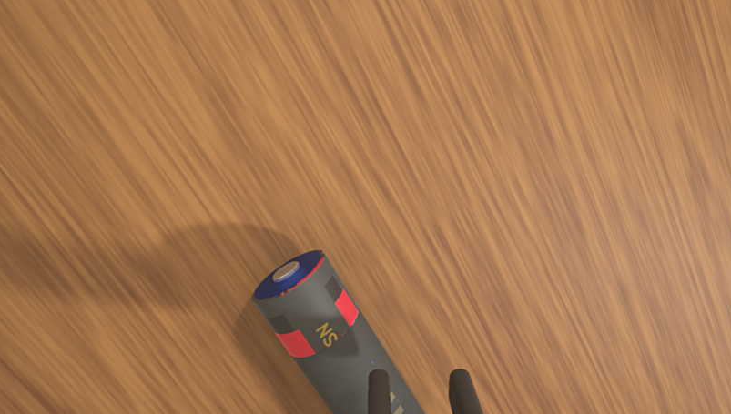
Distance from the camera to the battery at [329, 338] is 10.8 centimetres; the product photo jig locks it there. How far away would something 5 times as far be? That comes to 54 centimetres.
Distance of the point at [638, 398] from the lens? 16.3 centimetres from the camera.
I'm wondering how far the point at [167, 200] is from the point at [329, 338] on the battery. It comes to 5.7 centimetres.
